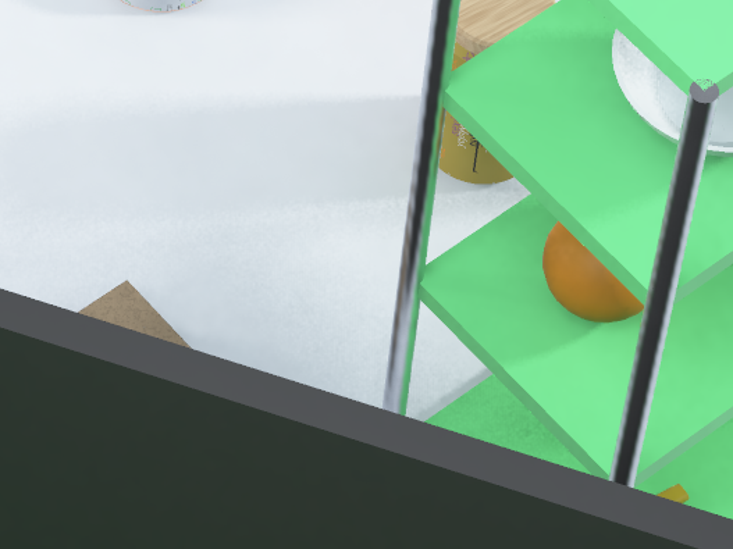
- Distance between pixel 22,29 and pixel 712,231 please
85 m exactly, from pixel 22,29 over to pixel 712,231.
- About 0.67 m, going by the photo. Is 85 m a typo?
